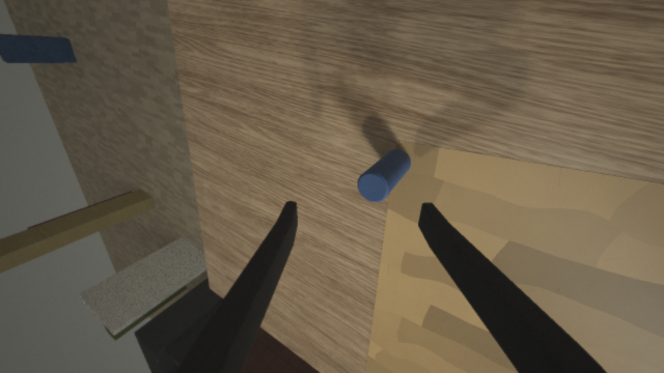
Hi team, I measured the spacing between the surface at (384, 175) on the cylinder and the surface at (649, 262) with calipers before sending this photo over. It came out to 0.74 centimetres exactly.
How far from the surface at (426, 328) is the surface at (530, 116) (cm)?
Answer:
roughly 21.2 centimetres
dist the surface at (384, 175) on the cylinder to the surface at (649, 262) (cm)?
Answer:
That 0.74 centimetres doesn't fit this picture. I'd estimate 16.1 centimetres.
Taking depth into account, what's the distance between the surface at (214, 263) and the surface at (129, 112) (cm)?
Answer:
roughly 230.1 centimetres
